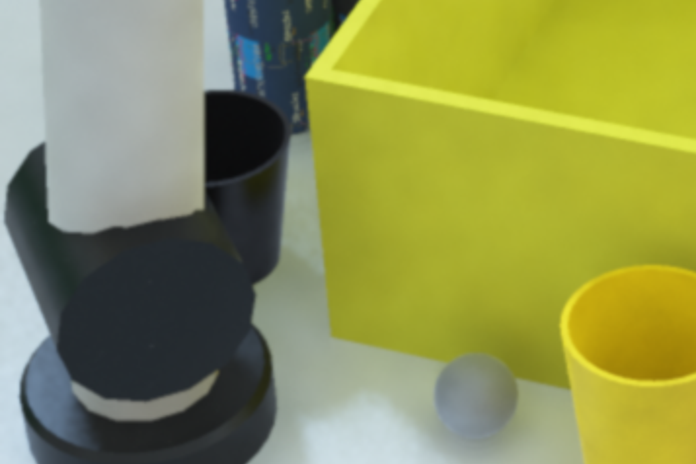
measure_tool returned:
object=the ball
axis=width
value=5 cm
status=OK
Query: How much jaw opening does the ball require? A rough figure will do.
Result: 5 cm
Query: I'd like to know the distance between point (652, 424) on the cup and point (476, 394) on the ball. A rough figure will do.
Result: 15 cm
